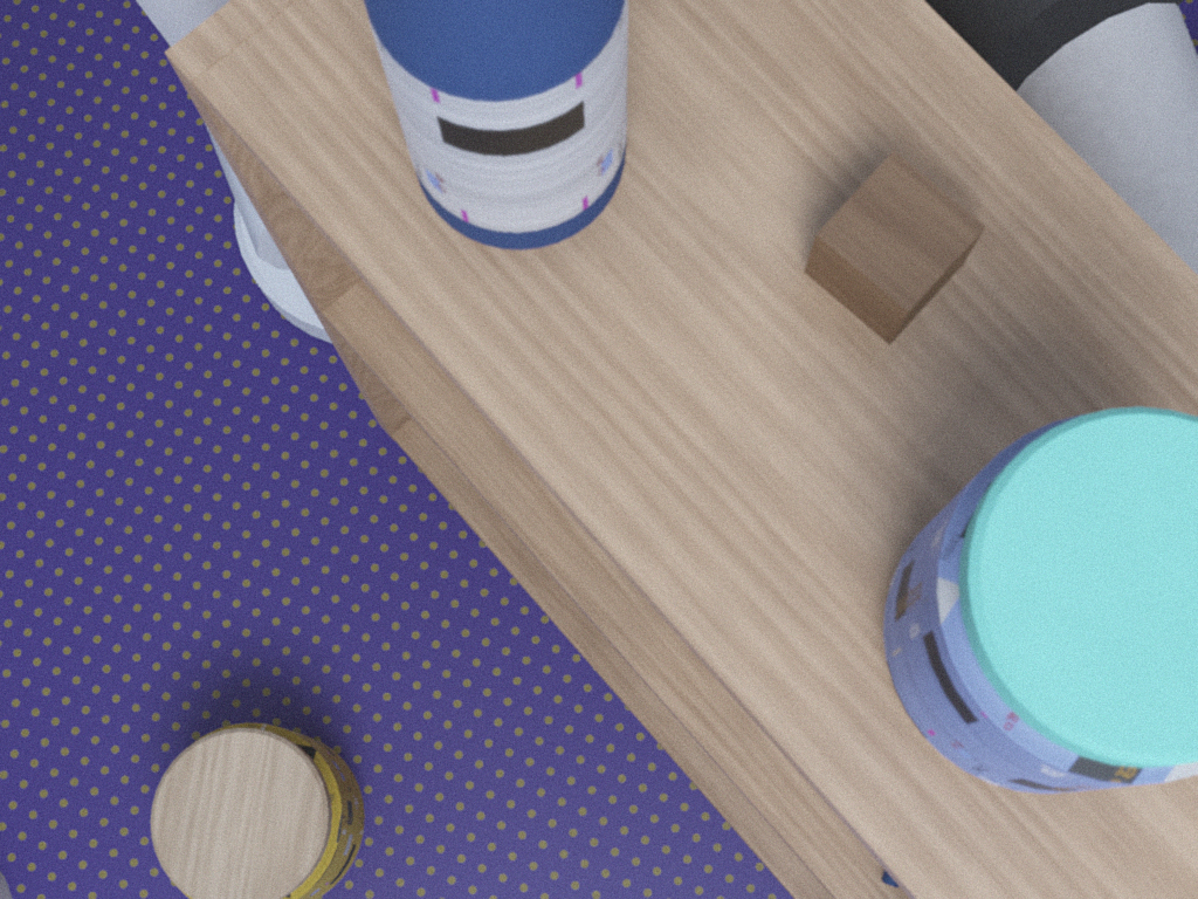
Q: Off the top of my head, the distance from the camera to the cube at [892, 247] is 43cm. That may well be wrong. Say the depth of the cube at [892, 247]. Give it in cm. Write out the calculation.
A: True size ~ 3.3 cm
Opposite edges: (842, 204), (940, 288)
Apparent size = sqrt((940 - 842)**2 + (288 - 204)**2) = 129 px
Focal length ~ 1770 px
Depth = focal length * true size / apparent size = 1770 * 3.3 / 129 = 45.3 cm
